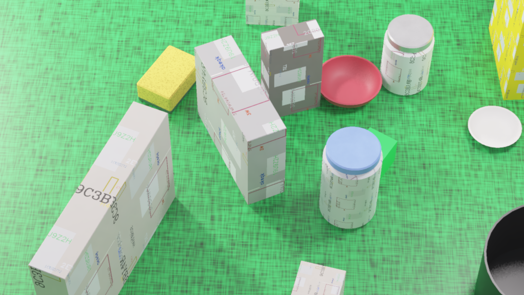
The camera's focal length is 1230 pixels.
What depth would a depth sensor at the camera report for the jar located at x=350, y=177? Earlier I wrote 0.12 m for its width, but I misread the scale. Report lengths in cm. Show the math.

True size ≈ 8.5 cm
Endpoints: (321, 173), (378, 181)
Apparent size = sqrt((378 - 321)^2 + (181 - 173)^2) = 58 px
Depth = focal length * true size / apparent size = 1230 * 8.5 / 58 = 180.3 cm
